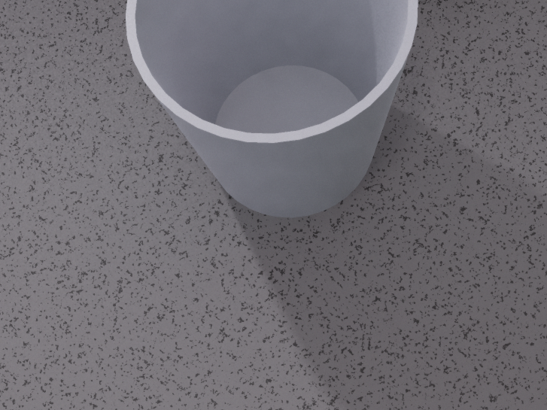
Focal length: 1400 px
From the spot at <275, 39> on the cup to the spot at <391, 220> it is 80 mm.
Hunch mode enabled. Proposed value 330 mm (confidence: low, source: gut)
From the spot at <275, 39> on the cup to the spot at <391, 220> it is 80 mm.
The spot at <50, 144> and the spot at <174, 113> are 125 mm apart.
